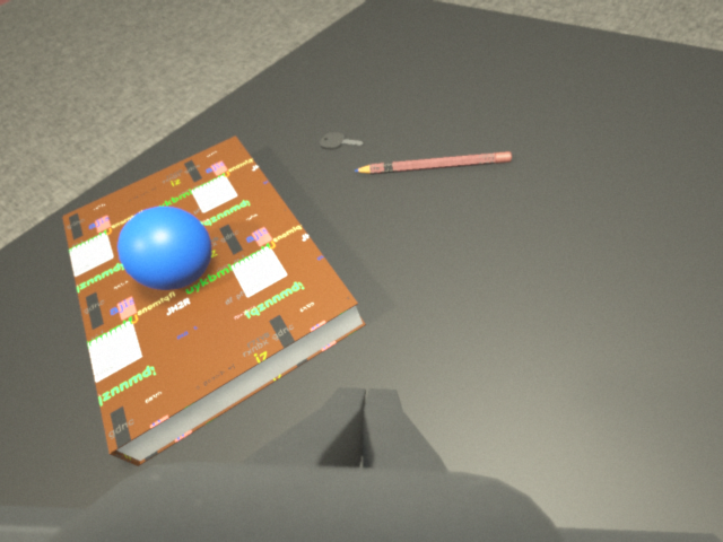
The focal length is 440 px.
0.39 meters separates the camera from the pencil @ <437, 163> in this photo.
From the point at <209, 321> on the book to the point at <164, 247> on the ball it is 0.056 meters.
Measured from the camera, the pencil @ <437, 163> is 0.39 meters away.
